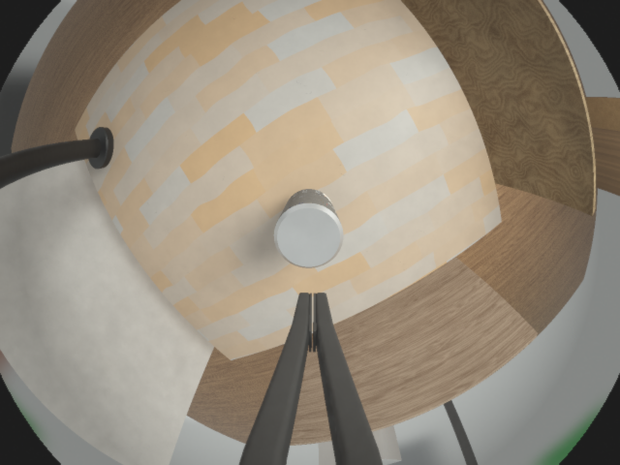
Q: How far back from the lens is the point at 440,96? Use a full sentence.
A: The distance between the lens and the point at 440,96 is 9.9 in.
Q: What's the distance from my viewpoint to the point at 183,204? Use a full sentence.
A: The distance from the camera to the point at 183,204 is 12.5 in.
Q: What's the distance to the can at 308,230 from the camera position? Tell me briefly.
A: The depth at the can at 308,230 is 8.5 in.
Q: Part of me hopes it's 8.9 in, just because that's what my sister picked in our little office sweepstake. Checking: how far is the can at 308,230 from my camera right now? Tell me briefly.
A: The depth at the can at 308,230 is 8.5 in.
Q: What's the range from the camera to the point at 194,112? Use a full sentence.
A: In camera coordinates, the point at 194,112 has a depth of 10.4 in.
